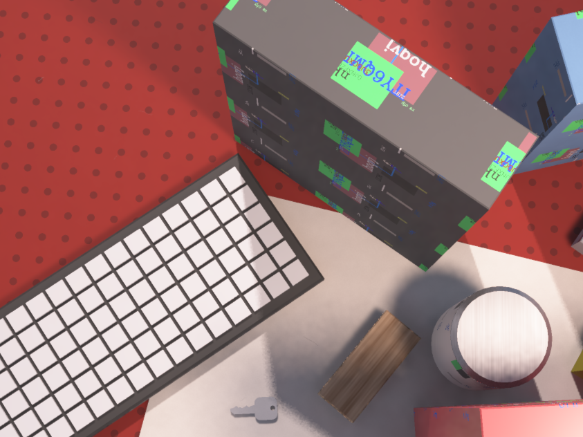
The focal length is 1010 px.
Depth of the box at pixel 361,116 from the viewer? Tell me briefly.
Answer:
Along the camera's viewing axis, the box at pixel 361,116 is 59.4 centimeters out.
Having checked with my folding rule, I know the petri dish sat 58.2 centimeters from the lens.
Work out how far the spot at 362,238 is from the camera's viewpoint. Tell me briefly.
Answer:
The spot at 362,238 sits 85.9 centimeters from the camera.
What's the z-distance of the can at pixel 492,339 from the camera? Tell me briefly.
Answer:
Along the camera's viewing axis, the can at pixel 492,339 is 73.4 centimeters out.
